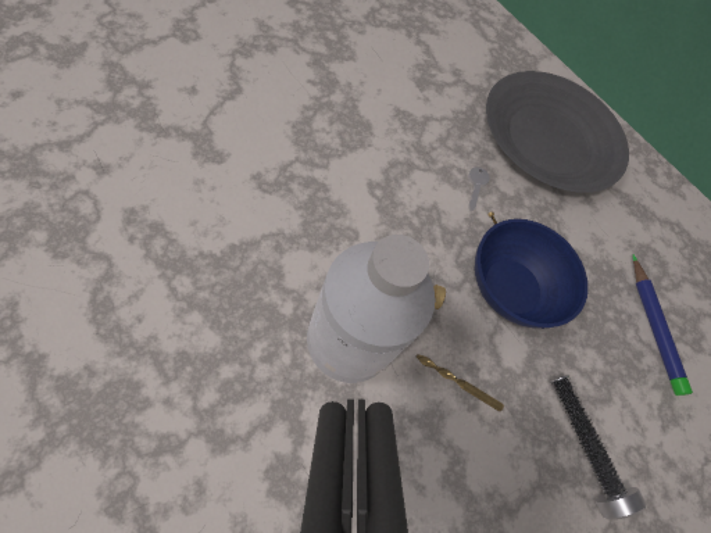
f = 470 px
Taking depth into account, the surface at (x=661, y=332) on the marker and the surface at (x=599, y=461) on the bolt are 14.1 centimetres apart.
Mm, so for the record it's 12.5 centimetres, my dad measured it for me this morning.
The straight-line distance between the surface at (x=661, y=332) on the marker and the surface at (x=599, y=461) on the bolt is 12.5 centimetres.
